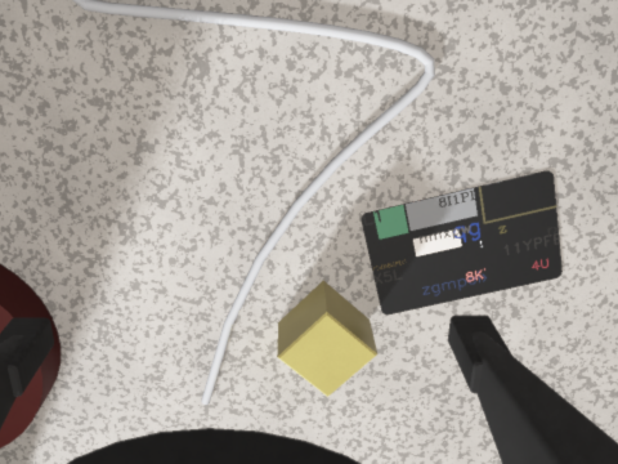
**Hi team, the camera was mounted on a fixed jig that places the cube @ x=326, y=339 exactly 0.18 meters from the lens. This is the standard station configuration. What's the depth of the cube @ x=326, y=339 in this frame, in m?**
0.18 meters

